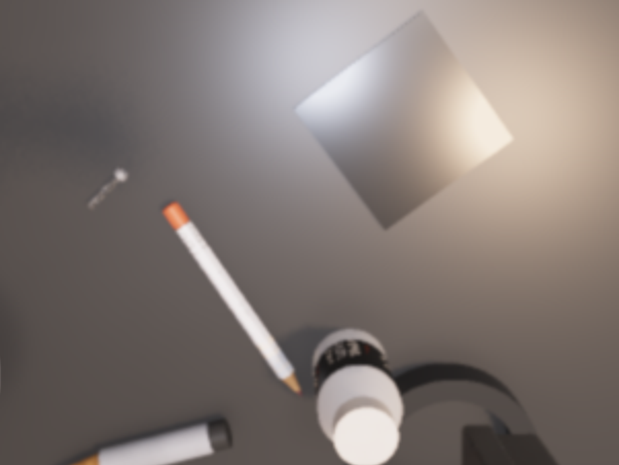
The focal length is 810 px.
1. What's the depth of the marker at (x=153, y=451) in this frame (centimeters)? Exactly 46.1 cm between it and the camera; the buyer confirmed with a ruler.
46.1 cm
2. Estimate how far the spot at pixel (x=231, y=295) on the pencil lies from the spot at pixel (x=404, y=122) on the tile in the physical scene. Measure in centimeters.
about 13.4 cm
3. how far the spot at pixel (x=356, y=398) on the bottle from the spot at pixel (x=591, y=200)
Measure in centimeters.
about 17.5 cm
